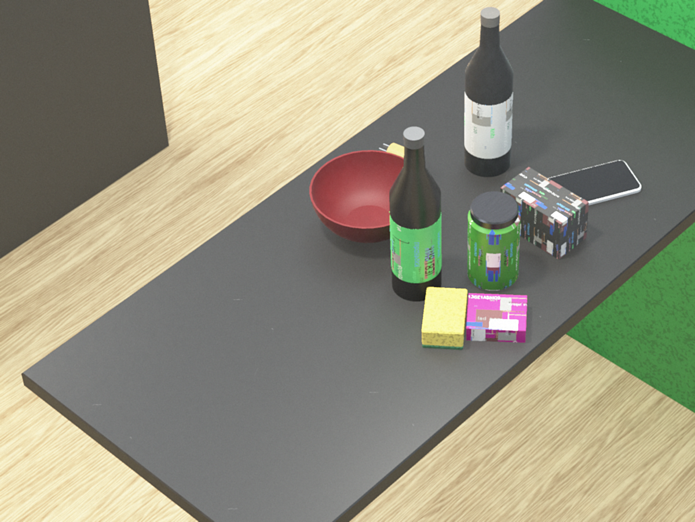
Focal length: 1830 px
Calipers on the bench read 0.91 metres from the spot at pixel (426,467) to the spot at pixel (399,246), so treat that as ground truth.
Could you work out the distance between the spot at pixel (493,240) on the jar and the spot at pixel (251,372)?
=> 0.35 metres
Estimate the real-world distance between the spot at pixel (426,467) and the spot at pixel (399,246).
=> 0.91 metres
